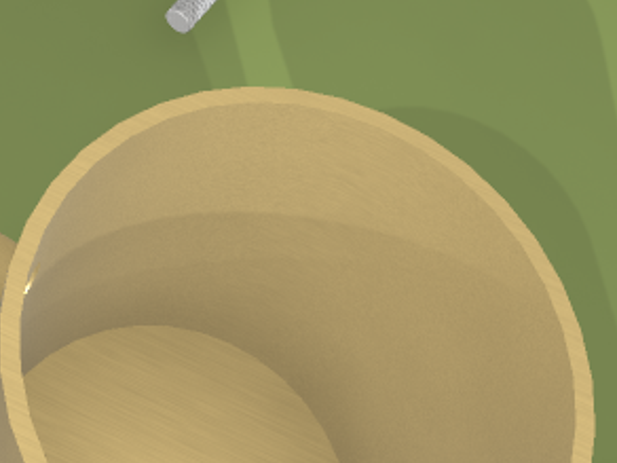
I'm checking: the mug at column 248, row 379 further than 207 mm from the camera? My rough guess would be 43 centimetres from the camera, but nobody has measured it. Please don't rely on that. Yes
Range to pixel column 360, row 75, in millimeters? 358 mm
